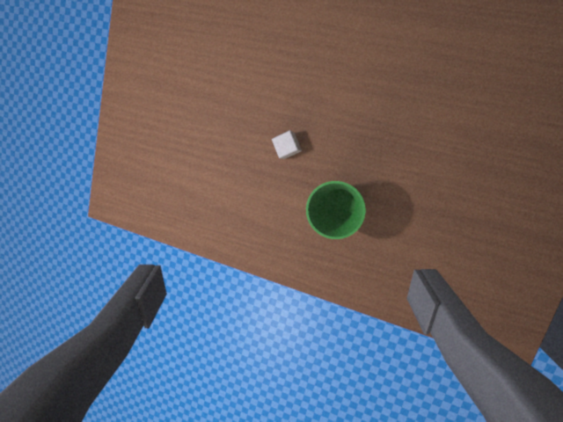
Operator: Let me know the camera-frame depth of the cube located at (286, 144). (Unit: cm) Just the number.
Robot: 45.2
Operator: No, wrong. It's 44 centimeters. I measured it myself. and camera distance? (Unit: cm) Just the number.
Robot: 44
